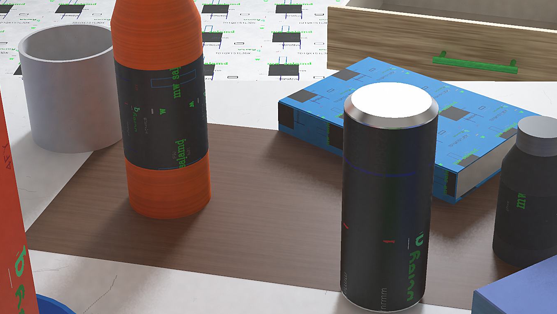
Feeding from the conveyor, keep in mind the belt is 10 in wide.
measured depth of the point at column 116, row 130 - 30.4 in.
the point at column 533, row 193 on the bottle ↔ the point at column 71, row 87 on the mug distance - 14 in.
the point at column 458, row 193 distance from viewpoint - 27.1 in.
